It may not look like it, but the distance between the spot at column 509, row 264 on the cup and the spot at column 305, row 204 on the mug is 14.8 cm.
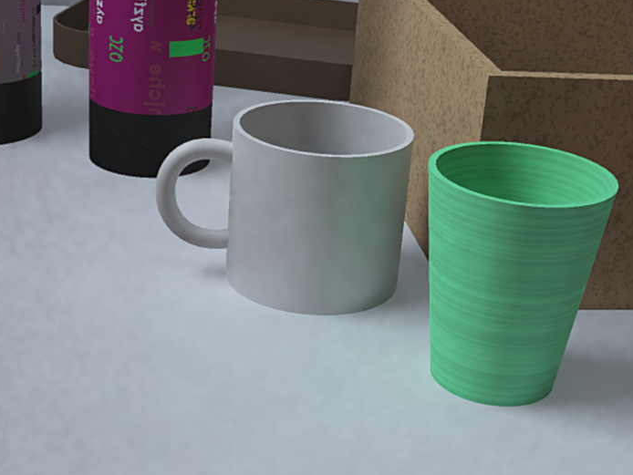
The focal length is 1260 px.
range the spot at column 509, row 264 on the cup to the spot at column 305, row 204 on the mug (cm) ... 14.8
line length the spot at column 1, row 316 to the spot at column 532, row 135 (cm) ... 32.7
